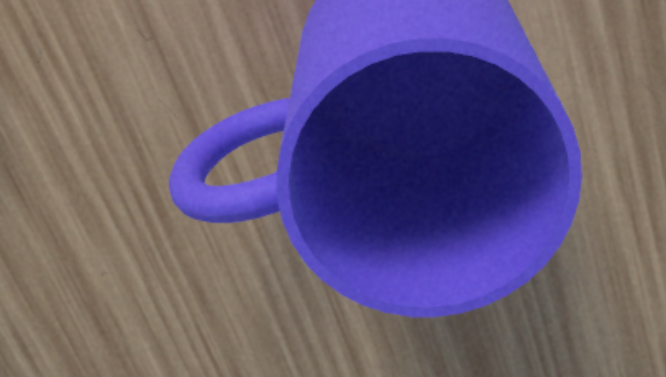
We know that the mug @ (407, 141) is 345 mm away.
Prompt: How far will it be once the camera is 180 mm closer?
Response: 165 mm

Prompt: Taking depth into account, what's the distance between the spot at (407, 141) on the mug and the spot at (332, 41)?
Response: 94 mm

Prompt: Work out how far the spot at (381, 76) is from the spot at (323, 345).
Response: 110 mm

